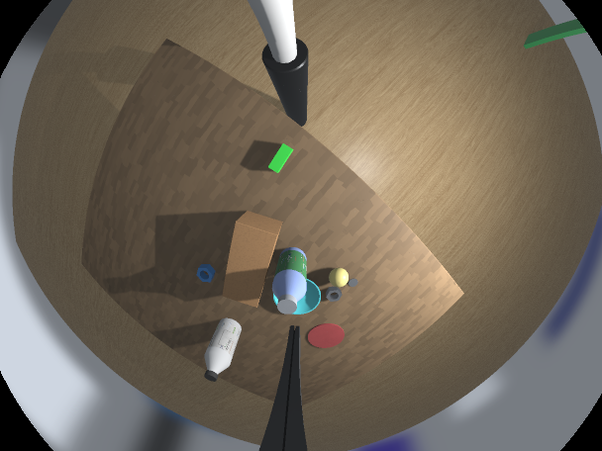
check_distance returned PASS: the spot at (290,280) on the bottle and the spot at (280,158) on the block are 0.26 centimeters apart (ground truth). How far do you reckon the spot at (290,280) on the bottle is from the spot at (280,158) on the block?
That 0.26 centimeters doesn't fit this picture. I'd estimate 21.2 centimeters.
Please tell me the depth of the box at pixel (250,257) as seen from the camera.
36.9 centimeters
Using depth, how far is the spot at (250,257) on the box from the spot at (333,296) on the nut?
22.9 centimeters
